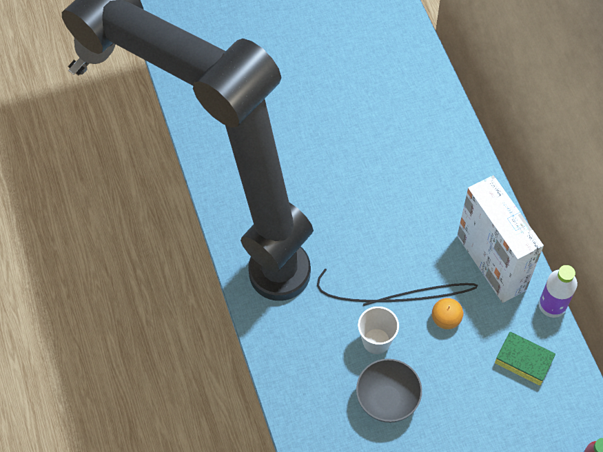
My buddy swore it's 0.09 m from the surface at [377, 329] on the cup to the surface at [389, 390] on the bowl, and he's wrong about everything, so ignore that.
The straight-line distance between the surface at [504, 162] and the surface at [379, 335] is 1.21 m.
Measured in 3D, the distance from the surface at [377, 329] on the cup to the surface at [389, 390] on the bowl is 0.13 m.
